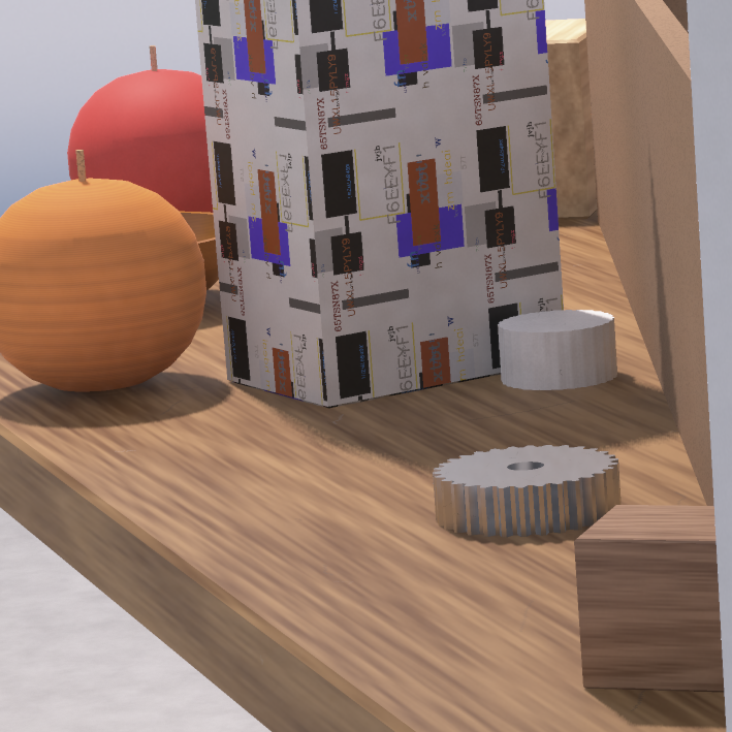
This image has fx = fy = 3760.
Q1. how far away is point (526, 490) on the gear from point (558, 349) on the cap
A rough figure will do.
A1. 19 cm.

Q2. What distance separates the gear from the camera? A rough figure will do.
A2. 101 cm.

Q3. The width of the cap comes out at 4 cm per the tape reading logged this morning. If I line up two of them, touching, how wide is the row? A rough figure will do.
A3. 8 cm.

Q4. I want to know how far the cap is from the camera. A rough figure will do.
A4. 128 cm.

